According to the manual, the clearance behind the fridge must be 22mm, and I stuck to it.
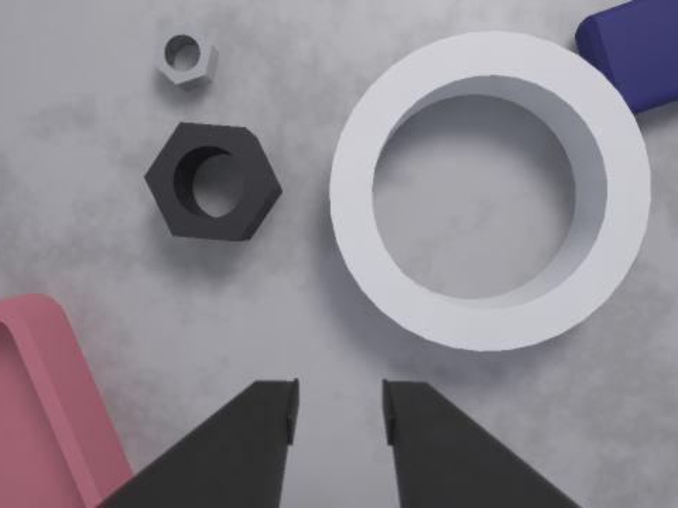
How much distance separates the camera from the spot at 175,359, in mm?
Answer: around 196mm
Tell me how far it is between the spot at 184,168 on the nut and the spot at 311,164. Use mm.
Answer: around 46mm
